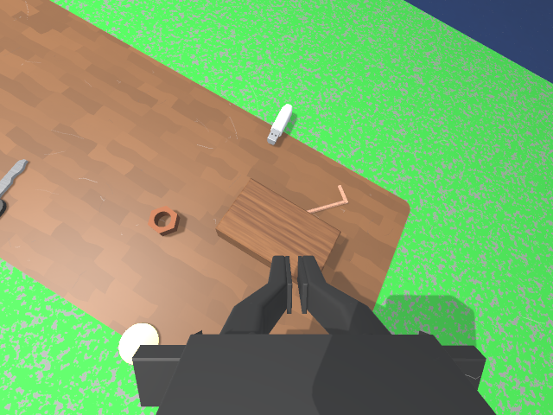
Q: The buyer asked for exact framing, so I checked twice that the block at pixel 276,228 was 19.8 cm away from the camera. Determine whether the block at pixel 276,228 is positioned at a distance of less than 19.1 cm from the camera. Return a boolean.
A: false
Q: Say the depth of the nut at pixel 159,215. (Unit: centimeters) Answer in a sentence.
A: The camera is separated from the nut at pixel 159,215 by 21.1 cm.
